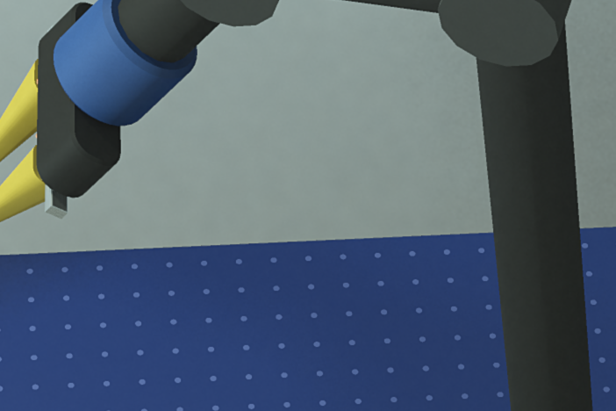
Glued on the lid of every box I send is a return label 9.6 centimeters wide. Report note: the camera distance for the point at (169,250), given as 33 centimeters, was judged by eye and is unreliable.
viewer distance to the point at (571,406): 190 centimeters.
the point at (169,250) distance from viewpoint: 236 centimeters.
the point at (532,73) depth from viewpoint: 171 centimeters.
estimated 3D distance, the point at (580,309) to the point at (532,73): 18 centimeters.
